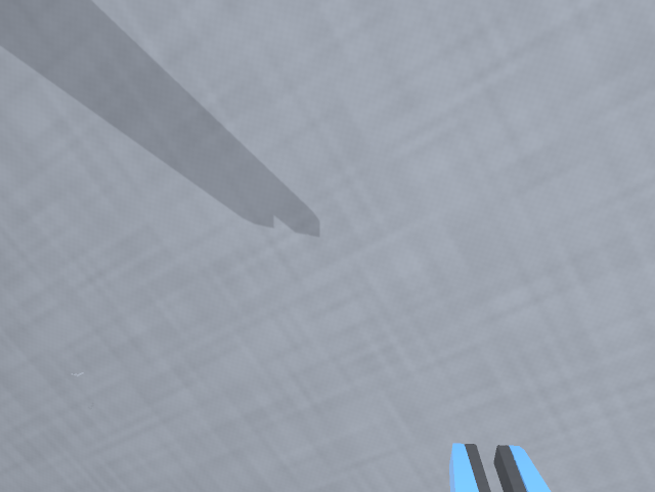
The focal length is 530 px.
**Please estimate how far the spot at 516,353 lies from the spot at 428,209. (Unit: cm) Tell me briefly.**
About 3.7cm.

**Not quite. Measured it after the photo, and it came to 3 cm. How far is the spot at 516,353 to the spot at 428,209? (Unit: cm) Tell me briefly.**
Straight line: 3cm.

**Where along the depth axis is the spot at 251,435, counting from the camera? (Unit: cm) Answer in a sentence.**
That's 10.8cm.

